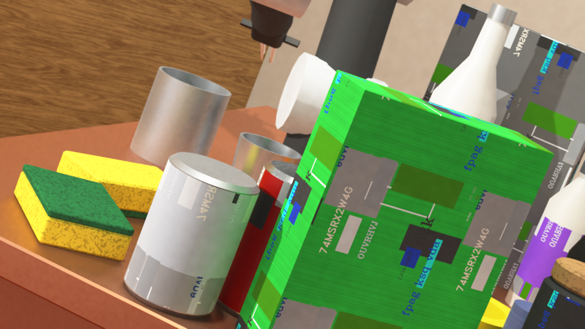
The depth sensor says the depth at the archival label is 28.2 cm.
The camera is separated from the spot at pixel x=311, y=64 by 132.3 cm.
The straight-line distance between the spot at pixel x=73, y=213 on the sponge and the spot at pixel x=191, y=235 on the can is 11.9 cm.
